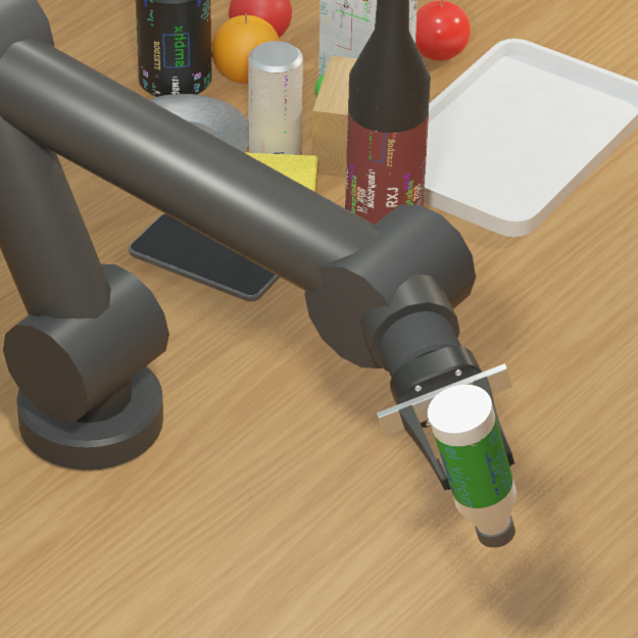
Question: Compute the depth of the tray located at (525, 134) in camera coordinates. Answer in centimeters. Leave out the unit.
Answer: 249

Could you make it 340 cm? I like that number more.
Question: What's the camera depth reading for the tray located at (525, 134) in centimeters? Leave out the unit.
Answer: 249

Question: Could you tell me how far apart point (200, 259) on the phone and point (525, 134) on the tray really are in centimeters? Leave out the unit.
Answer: 39

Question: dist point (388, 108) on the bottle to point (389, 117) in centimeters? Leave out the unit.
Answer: 1

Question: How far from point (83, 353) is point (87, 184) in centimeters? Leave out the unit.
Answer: 43

